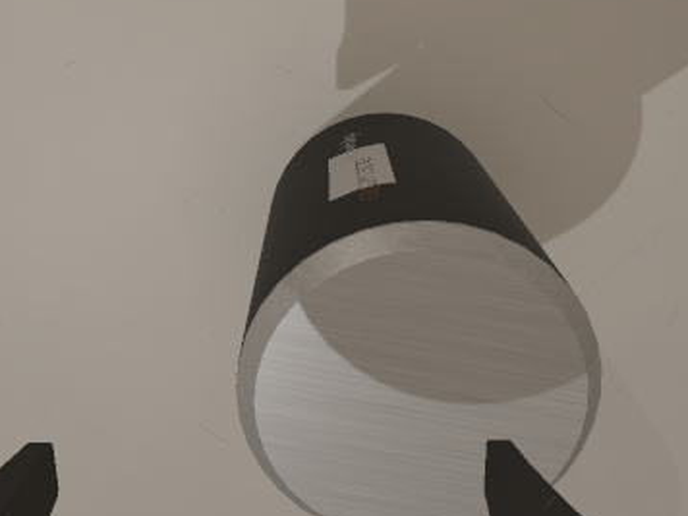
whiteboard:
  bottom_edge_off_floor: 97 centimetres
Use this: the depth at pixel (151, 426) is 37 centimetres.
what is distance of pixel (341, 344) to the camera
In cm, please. 19.3 centimetres
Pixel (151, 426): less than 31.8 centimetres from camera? no
